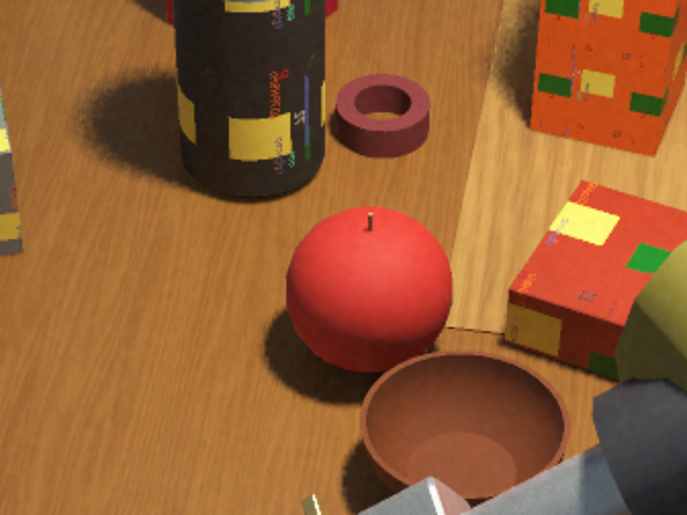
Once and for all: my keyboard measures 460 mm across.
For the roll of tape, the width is 51 mm.
